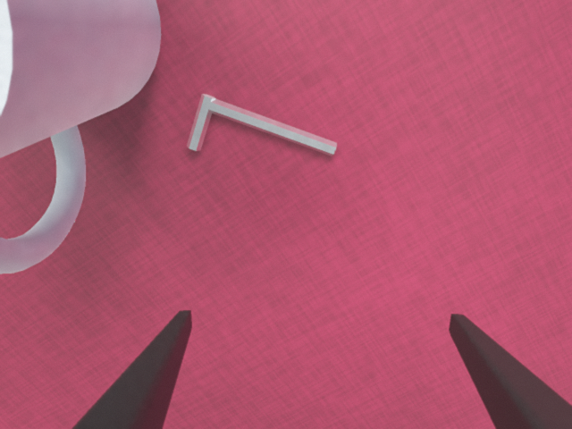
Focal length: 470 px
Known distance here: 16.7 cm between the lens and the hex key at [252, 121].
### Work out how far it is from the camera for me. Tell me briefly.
Using the given value, 16.7 cm.

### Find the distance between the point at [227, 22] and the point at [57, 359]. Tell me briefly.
Straight line: 15.8 cm.

